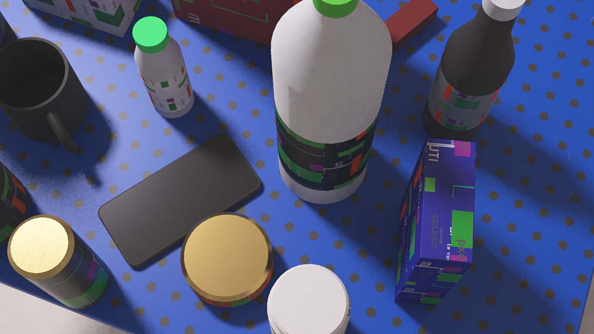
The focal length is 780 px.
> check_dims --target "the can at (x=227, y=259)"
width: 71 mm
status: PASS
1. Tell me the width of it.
71 mm
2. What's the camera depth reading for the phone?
639 mm.
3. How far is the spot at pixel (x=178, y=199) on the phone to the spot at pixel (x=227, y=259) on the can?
Straight line: 75 mm.
